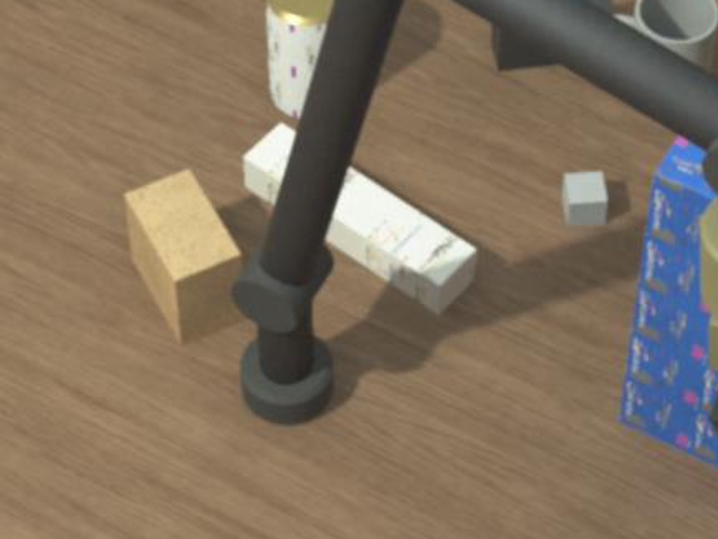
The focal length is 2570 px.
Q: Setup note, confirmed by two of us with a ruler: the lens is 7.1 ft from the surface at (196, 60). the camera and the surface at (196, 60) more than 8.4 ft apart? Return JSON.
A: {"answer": false}
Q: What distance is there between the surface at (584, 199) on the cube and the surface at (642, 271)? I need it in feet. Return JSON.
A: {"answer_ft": 0.8}
